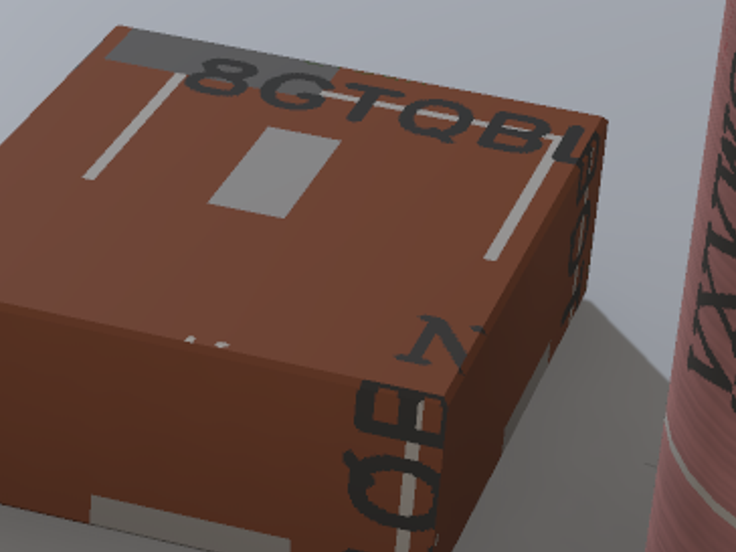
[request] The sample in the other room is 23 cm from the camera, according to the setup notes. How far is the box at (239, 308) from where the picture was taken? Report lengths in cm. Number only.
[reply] 37.6
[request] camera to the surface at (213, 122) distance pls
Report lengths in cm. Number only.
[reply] 42.3
